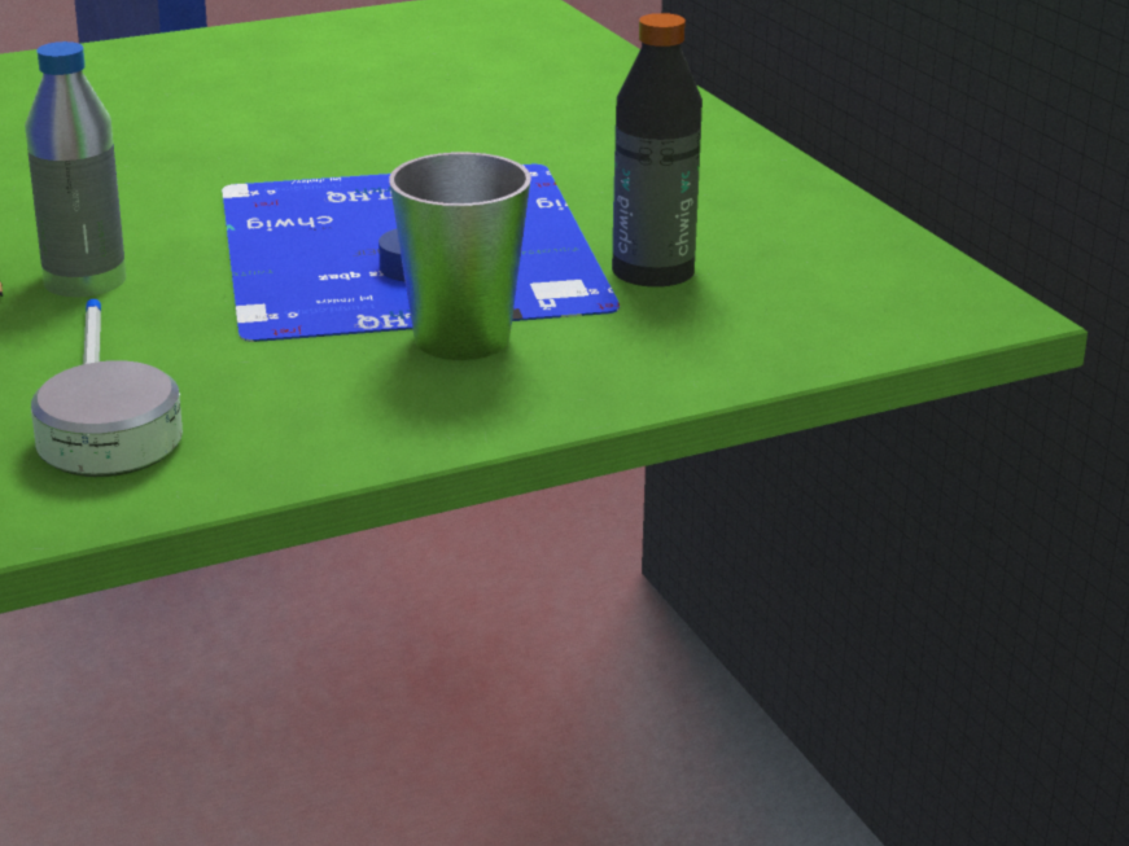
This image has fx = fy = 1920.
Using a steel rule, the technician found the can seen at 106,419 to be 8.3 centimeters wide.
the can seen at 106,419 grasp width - 8.3 centimeters
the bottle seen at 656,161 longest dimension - 18.7 centimeters
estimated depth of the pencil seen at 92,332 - 124 centimeters
